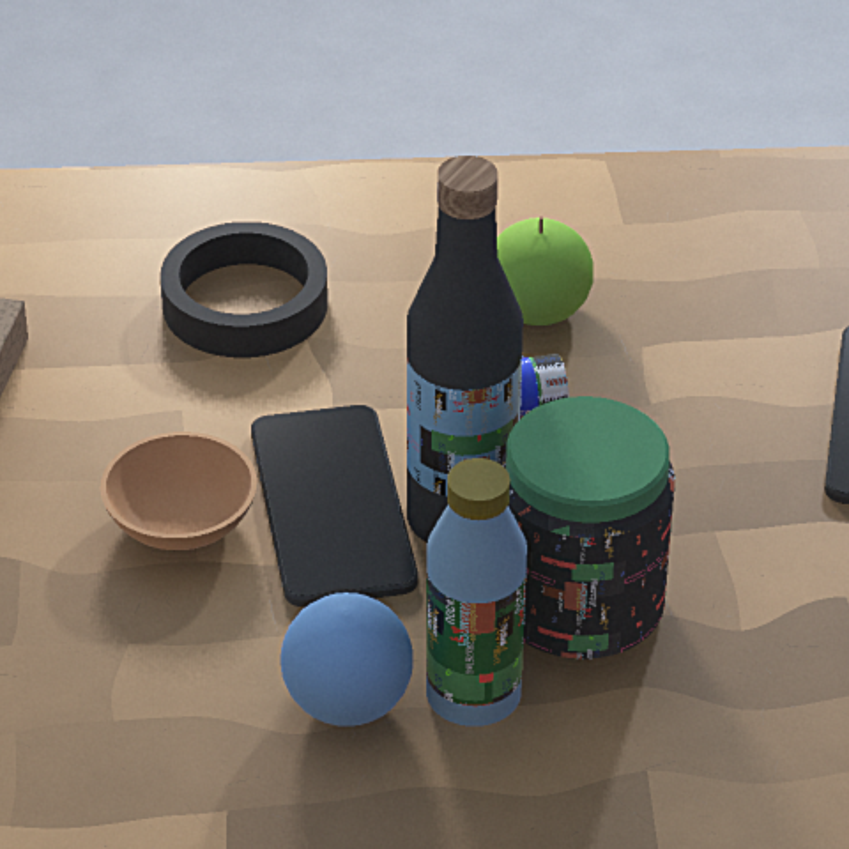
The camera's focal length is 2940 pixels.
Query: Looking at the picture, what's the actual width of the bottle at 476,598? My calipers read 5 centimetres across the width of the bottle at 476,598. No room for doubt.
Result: 5 centimetres
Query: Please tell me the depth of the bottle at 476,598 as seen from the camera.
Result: That's 150 centimetres.
